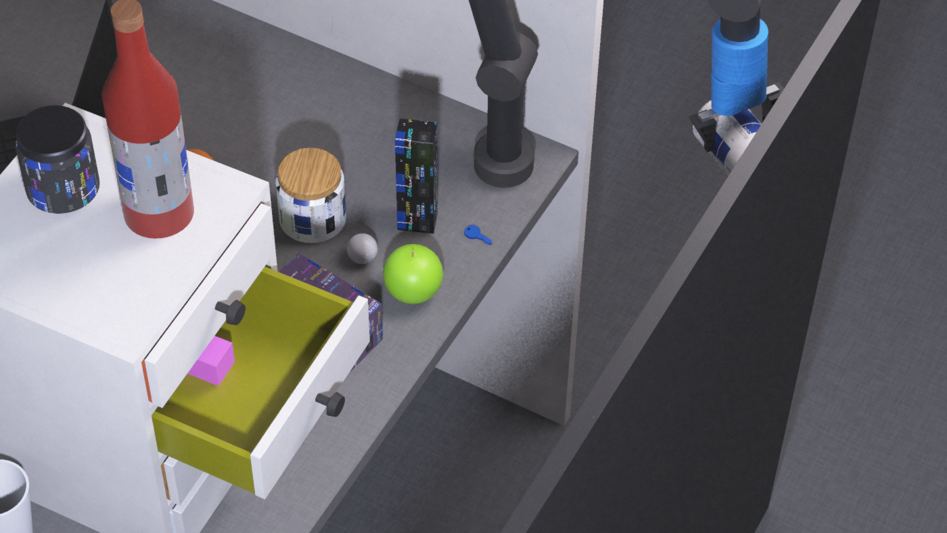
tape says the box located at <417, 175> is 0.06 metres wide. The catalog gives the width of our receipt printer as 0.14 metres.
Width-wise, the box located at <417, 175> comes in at 0.06 metres.
